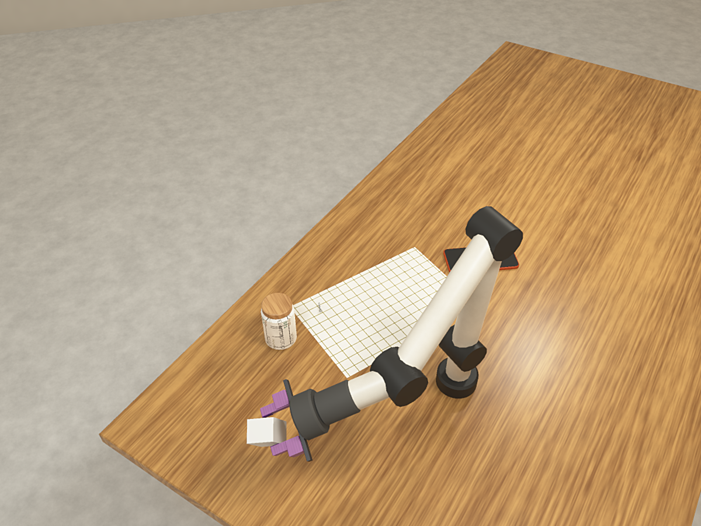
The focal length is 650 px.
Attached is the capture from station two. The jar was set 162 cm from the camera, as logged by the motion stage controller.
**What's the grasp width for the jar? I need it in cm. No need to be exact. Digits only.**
8

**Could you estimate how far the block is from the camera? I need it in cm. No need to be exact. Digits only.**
125

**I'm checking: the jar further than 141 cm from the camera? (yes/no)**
yes

